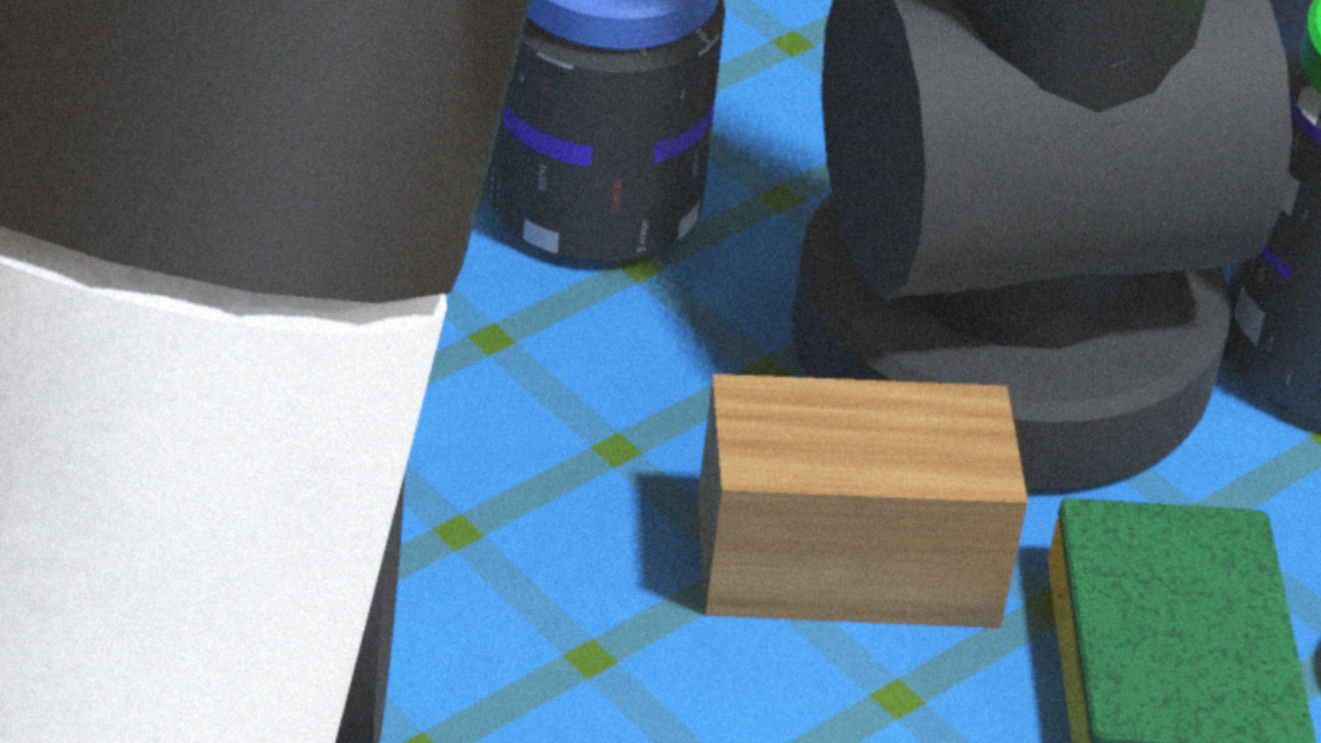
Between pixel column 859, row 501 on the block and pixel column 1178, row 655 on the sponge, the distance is 9.3 cm.
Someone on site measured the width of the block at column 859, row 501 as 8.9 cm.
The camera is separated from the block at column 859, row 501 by 91 cm.
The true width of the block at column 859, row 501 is 8.9 cm.
